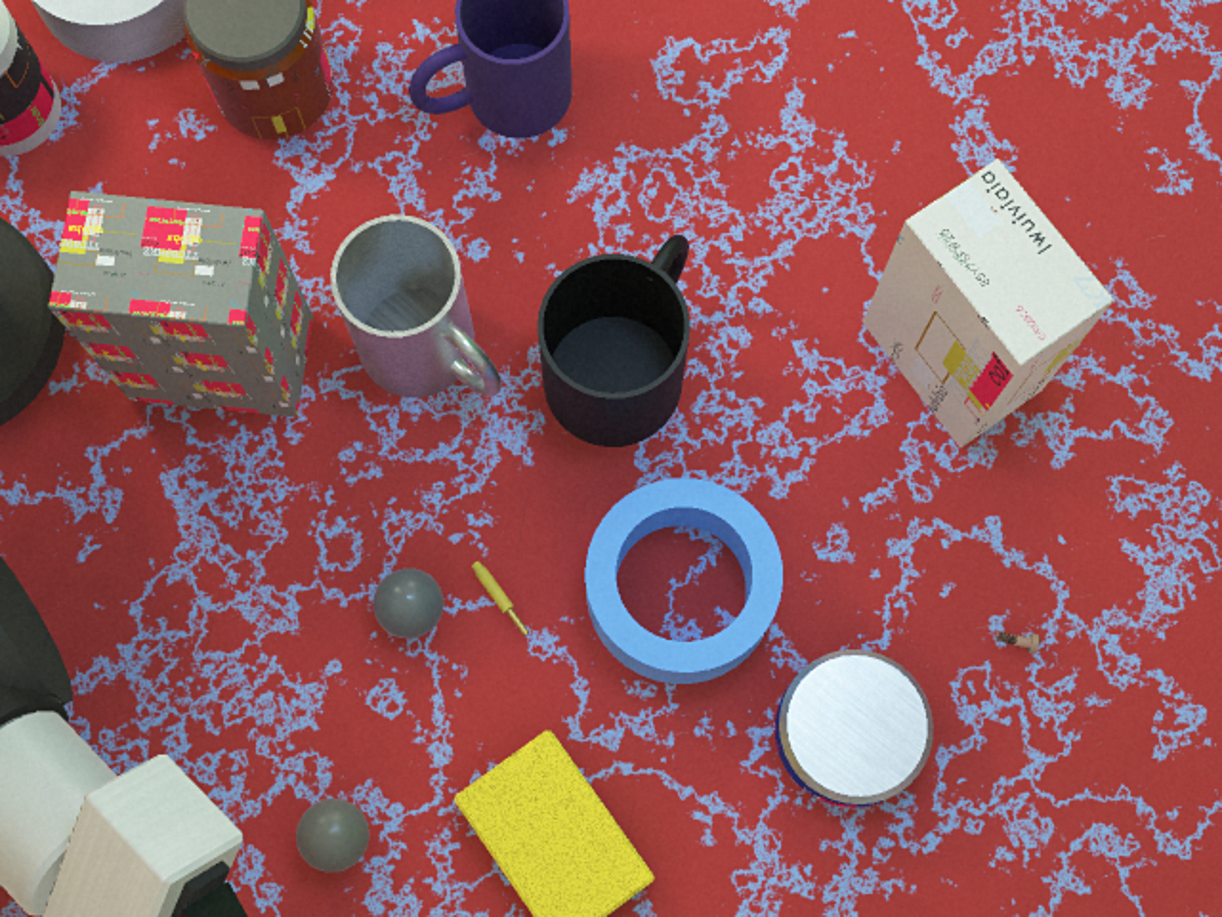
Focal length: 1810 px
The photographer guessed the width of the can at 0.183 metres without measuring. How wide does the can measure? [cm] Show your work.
Distance ≈ 99.5 cm
Edges: (783, 763), (923, 693)
Size in pixels = √((923 − 783)² + (763 − 693)²) = 157 px
Actual size = distance × size in pixels / focal length = 99.5 × 157 / 1810 = 8.6 cm
